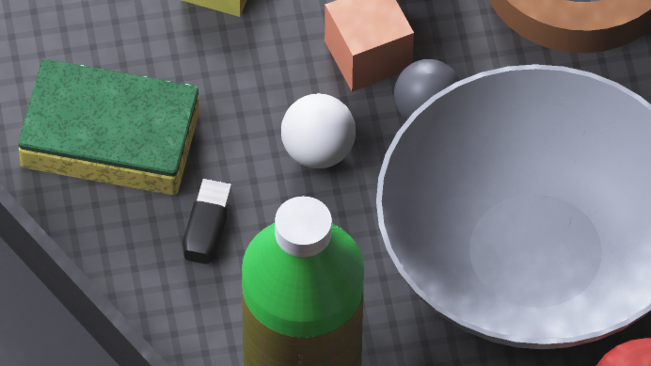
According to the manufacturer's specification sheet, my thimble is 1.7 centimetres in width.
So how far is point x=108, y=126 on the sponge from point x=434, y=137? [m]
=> 0.19 metres.
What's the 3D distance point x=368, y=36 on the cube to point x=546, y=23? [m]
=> 0.11 metres.
